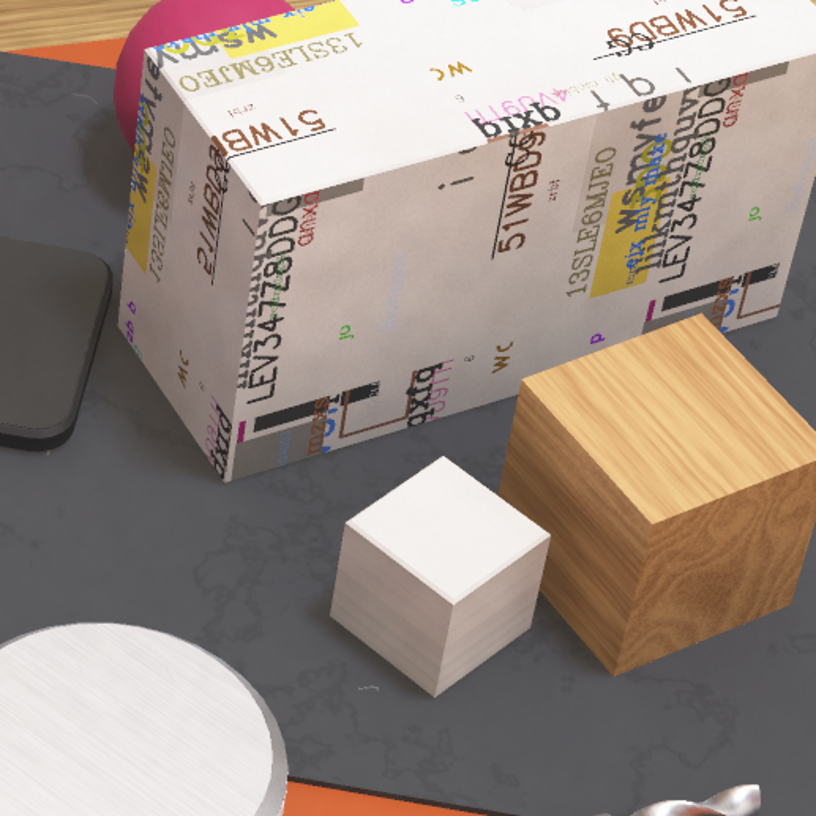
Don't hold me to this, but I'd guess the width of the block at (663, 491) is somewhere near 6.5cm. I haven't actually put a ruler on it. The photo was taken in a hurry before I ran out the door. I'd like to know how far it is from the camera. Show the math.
Physical span: about 6.9 cm
Edge pixels: (551, 534), (811, 428)
Span in the image = sqrt((811 - 551)^2 + (534 - 428)^2) = 281 px
Focal length: about 3640 px
Depth = focal length * physical span / span in the image = 3640 * 6.9 / 281 = 89.4 cm
